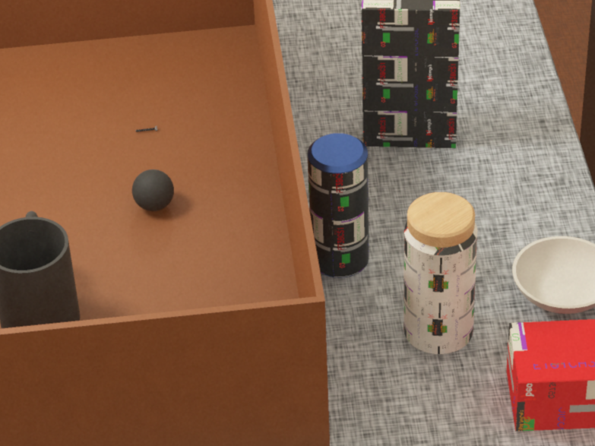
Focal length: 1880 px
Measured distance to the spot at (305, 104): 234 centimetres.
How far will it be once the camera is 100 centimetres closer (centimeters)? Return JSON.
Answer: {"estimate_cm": 134}
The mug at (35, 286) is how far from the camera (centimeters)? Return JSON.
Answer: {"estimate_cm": 198}
